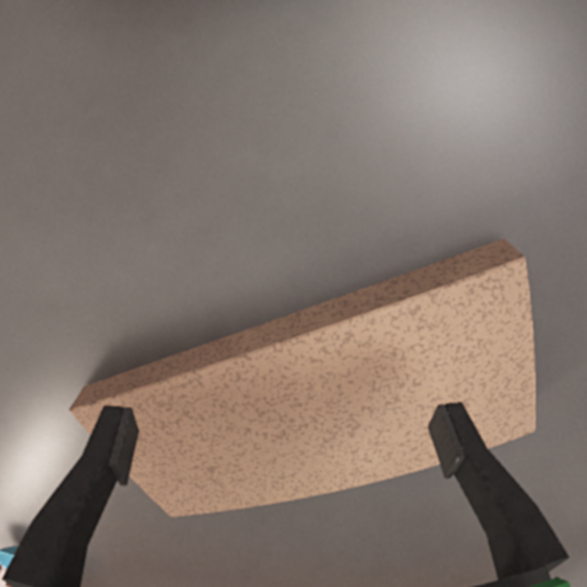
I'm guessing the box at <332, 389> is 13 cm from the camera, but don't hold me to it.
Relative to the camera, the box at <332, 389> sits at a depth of 16 cm.
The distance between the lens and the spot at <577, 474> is 22 cm.
